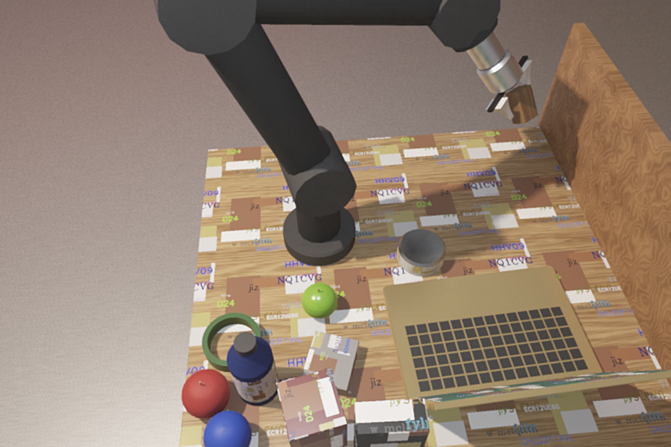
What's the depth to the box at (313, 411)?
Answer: 61.6 cm.
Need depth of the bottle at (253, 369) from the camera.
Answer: 71.5 cm.
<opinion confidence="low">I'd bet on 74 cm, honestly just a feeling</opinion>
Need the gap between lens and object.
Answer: 71.5 cm.
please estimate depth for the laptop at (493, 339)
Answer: 84.5 cm.
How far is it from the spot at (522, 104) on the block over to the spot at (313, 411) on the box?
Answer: 60.3 cm.
